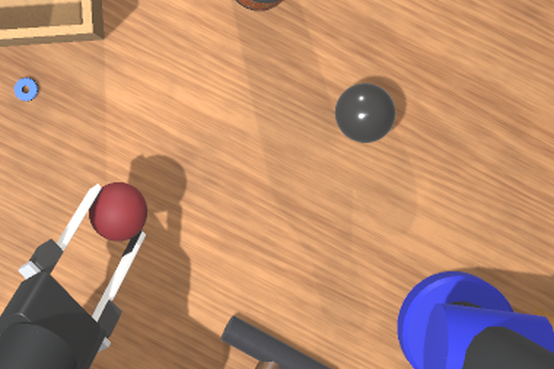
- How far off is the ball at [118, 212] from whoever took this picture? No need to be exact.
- Somewhere near 91cm.
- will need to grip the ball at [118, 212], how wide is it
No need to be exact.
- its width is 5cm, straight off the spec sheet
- 5cm
